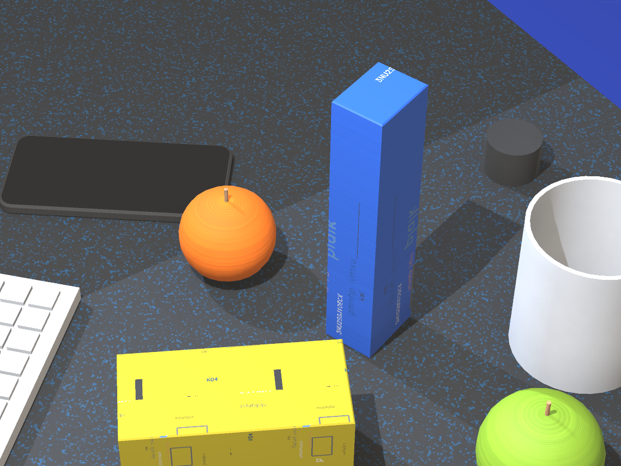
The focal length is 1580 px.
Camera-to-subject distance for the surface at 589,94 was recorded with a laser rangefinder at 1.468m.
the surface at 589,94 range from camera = 1.468m
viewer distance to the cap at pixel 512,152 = 1.353m
